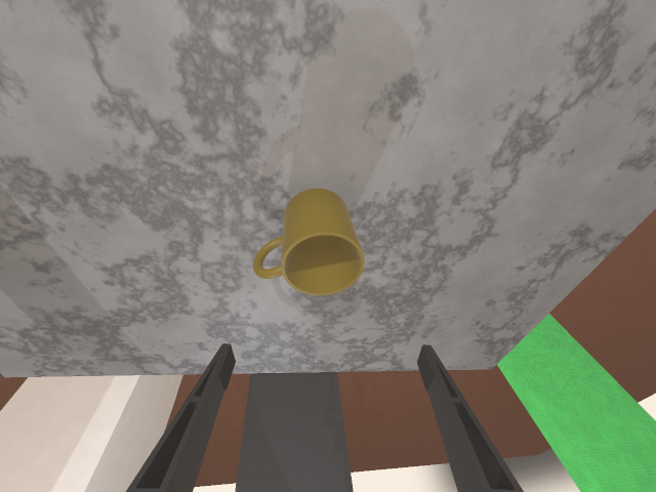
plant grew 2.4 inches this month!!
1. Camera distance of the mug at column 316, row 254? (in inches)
Around 11.9 inches.
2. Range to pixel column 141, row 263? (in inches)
12.3 inches or so.
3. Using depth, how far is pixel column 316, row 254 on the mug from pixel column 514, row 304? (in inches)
That's roughly 14.8 inches.
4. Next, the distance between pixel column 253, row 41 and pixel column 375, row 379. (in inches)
90.9 inches
